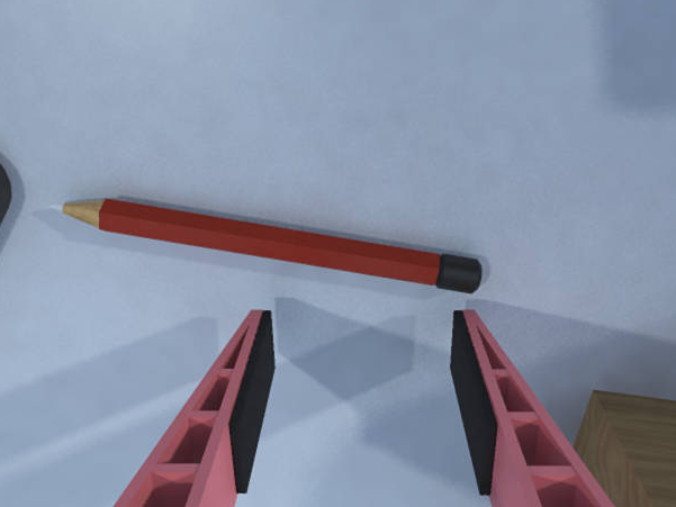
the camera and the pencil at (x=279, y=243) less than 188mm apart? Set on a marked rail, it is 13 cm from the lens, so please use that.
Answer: yes
